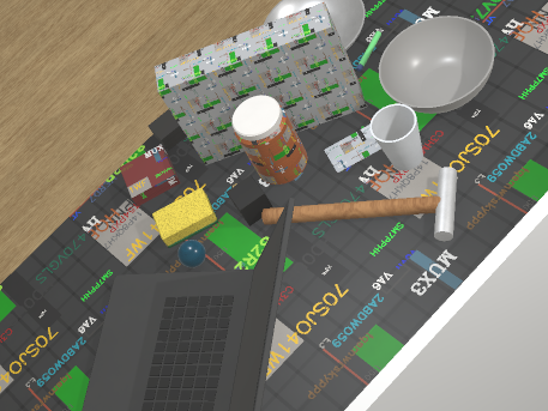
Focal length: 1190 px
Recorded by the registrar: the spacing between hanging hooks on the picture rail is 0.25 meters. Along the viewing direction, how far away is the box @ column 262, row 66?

About 1.77 meters from the camera.

